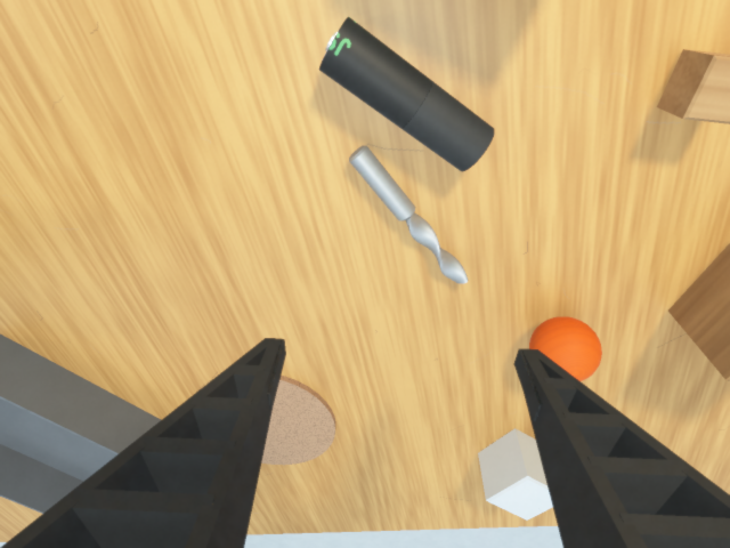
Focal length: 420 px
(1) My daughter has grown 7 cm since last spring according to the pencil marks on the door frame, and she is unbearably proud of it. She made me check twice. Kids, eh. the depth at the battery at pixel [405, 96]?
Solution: 15.6 cm.
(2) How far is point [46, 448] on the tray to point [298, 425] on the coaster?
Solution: 21.3 cm.
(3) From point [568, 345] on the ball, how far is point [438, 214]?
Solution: 9 cm.
